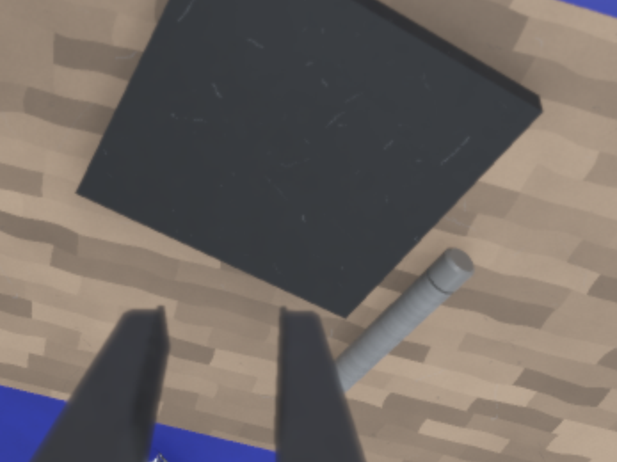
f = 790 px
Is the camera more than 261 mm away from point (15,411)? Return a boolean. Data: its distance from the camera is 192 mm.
False

